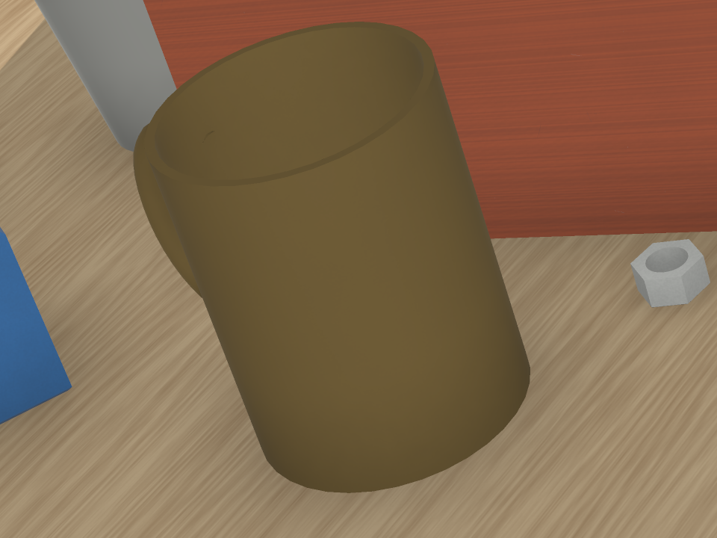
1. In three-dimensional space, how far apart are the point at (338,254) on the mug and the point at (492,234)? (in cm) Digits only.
14.2
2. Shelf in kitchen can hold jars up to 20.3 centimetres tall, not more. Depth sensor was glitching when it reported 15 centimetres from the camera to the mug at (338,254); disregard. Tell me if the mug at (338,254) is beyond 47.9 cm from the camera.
yes
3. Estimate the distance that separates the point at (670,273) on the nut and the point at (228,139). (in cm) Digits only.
13.5
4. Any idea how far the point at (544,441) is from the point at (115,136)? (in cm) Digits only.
28.1
